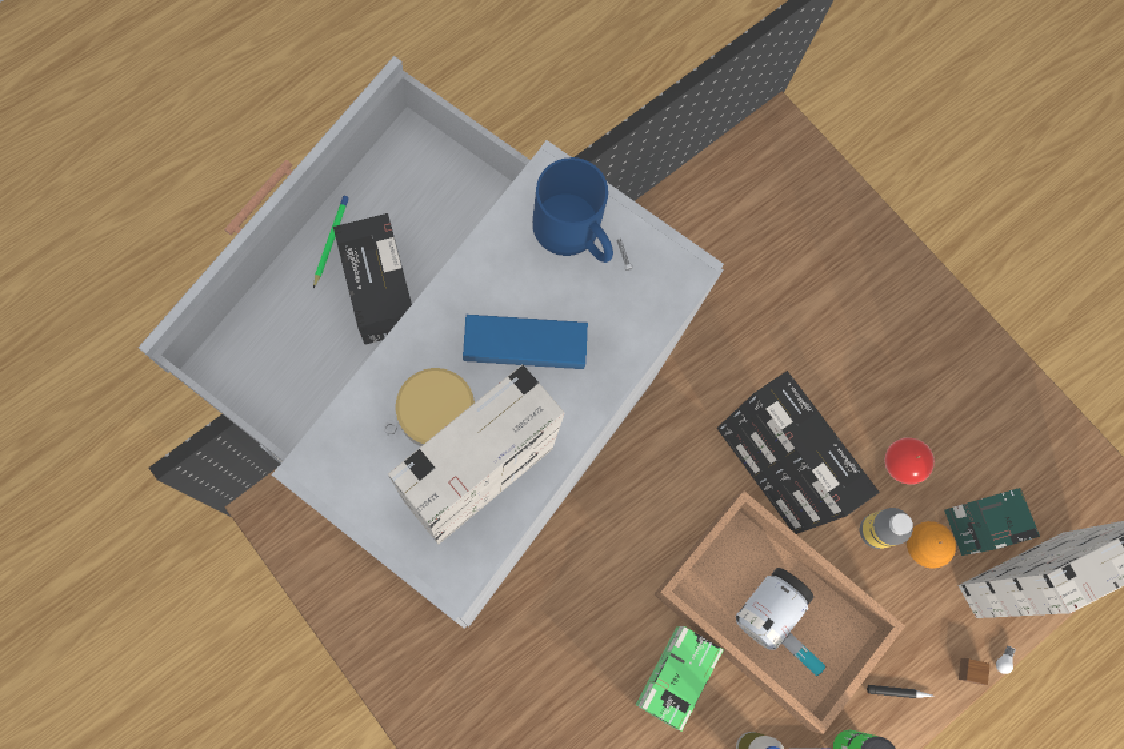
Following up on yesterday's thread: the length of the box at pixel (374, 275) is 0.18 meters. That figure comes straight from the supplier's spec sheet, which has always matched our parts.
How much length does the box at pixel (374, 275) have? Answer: 0.18 meters
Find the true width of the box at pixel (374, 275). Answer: 0.09 meters
